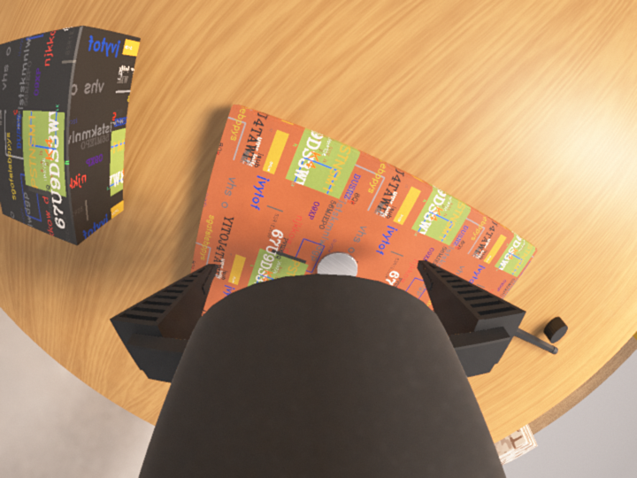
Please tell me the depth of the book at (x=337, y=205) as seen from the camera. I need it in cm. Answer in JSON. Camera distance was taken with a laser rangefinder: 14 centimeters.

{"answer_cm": 14}

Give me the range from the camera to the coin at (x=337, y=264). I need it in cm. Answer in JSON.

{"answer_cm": 15.4}

